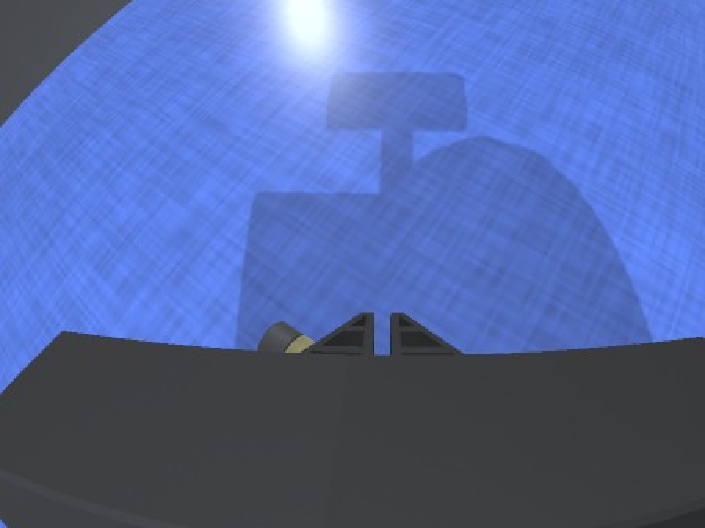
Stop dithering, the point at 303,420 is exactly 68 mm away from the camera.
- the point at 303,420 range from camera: 68 mm
